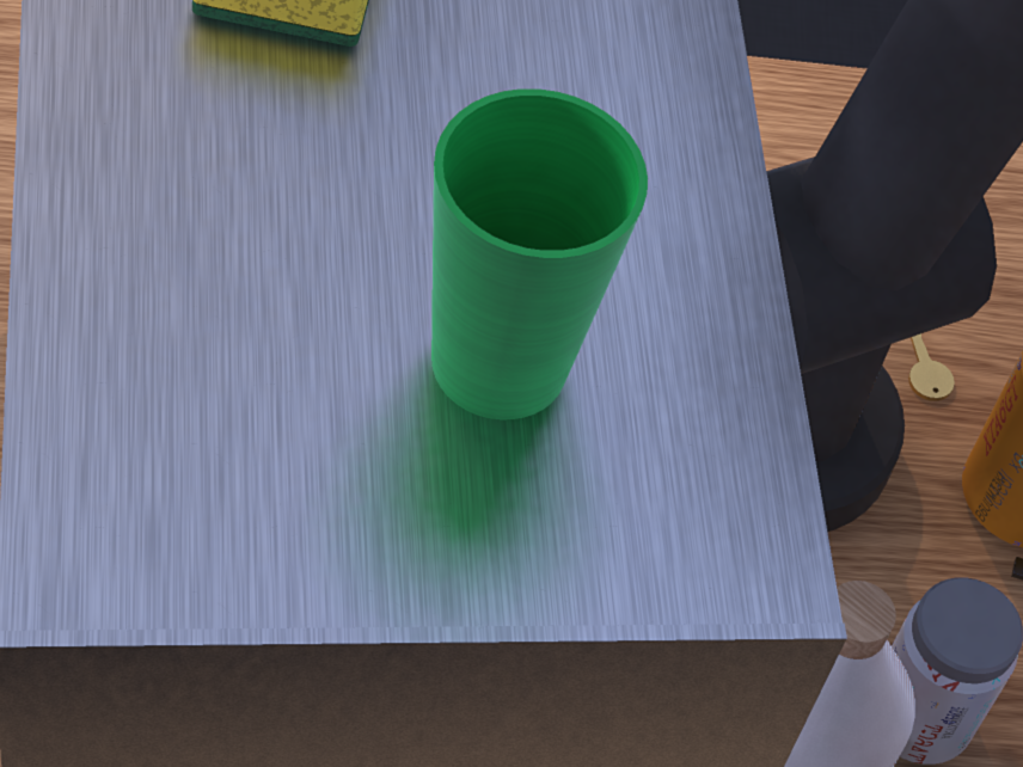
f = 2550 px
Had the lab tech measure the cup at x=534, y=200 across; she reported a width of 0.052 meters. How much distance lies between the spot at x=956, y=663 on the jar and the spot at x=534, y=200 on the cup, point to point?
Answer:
I get 0.396 meters.
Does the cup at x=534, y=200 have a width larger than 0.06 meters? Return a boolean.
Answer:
false
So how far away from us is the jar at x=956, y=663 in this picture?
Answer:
The camera is 1.039 meters from the jar at x=956, y=663.
